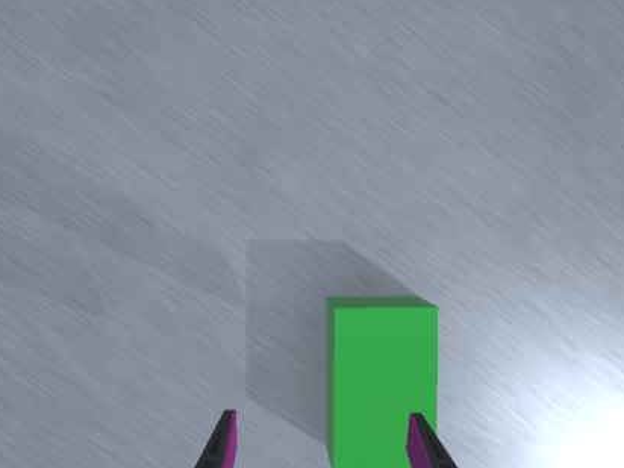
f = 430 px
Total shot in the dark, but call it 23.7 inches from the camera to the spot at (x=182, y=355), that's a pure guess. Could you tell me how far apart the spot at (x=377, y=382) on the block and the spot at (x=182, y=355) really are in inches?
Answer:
3.4 inches.
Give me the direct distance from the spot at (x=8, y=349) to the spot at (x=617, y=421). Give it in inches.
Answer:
11.1 inches.
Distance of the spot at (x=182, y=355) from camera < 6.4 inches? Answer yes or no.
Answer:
No.
